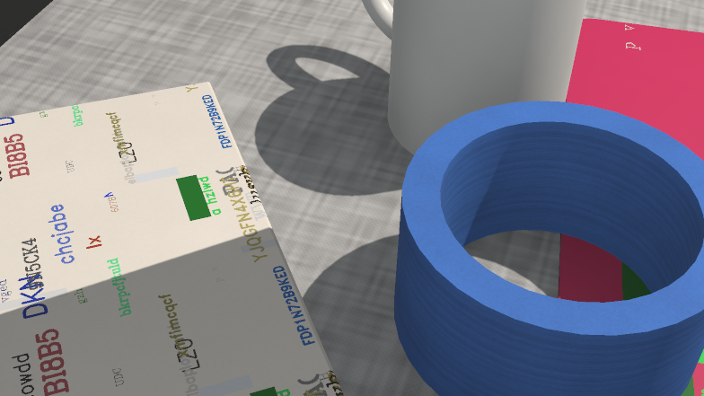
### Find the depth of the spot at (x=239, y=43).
About 415 mm.

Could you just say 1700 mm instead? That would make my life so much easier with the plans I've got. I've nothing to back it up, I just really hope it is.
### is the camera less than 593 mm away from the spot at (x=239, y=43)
Yes.

